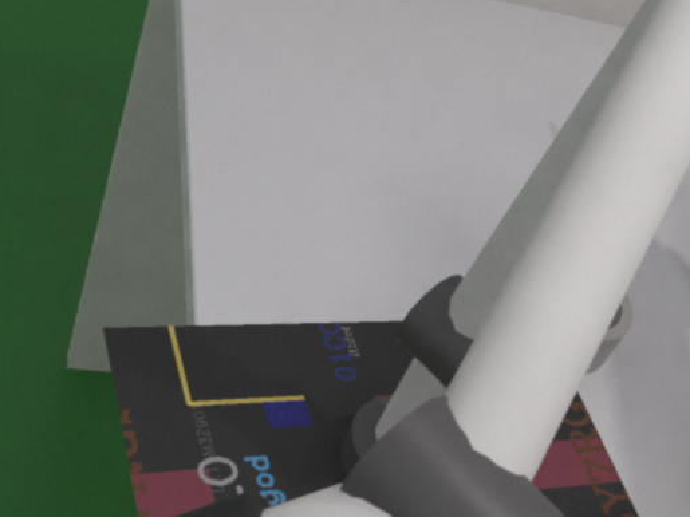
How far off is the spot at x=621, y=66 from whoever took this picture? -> 61.7 centimeters
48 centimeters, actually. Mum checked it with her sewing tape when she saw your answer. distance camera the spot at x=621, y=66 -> 48 centimeters
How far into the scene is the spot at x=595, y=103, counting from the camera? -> 49.2 centimeters
